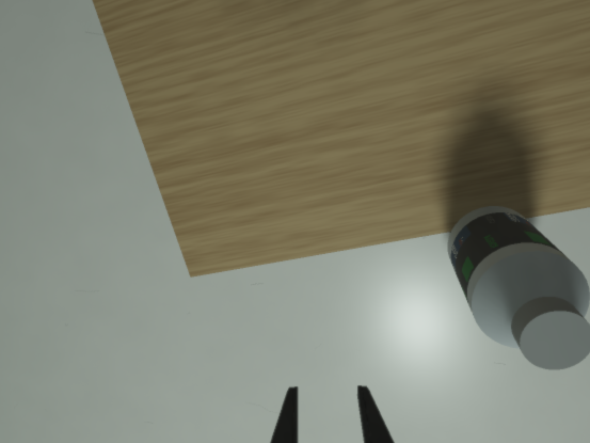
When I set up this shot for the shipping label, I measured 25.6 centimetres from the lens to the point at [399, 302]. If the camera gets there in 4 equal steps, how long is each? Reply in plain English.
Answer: That comes to 6.4 centimetres.
